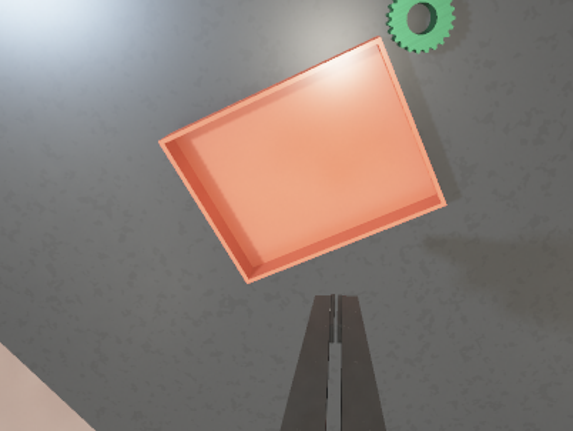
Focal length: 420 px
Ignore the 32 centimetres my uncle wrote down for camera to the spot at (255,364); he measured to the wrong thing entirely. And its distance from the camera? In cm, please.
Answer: Roughly 27.7cm from the viewpoint.
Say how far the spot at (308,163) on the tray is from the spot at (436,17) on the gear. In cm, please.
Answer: It comes to 9cm.
